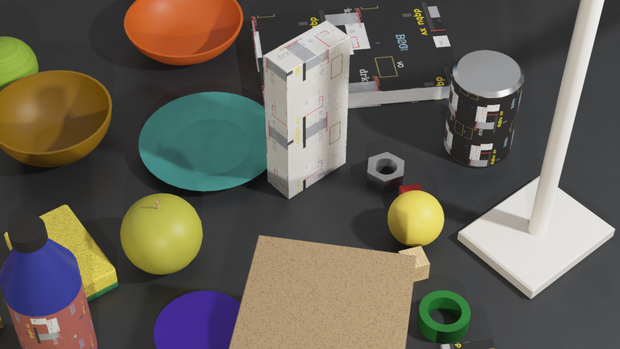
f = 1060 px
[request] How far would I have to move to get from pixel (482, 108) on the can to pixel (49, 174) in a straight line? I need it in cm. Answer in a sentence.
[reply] It's about 46.9 cm.
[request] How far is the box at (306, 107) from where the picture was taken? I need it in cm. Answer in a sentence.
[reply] It's about 105.3 cm away.
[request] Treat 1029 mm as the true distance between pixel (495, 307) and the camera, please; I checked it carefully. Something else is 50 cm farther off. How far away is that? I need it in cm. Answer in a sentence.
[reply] Going by the figure you gave, it's 152.9 cm.
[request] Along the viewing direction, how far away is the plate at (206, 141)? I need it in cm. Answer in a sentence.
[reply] The depth is 118 cm.
